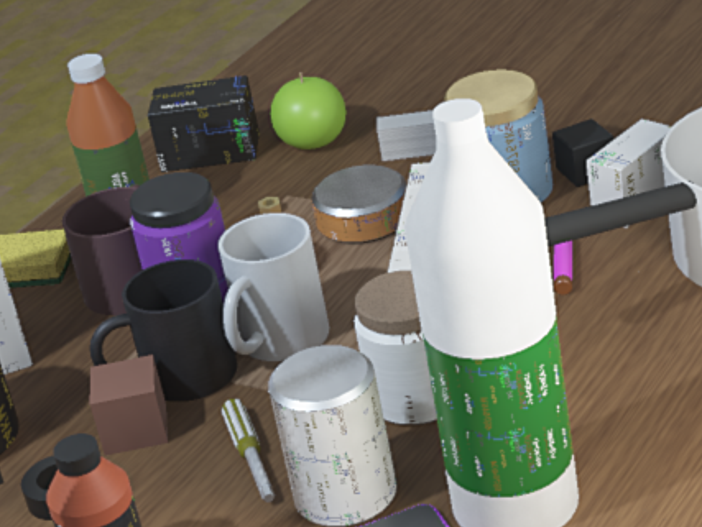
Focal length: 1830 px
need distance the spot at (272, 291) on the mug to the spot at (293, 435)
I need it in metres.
0.208 metres
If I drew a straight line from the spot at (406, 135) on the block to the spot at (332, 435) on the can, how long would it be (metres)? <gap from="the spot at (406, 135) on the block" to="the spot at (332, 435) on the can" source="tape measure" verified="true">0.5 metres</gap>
0.5 metres
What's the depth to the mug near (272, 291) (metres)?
1.362 metres
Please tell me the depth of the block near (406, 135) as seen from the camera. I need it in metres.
1.622 metres
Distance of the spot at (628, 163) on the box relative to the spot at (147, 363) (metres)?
0.416 metres
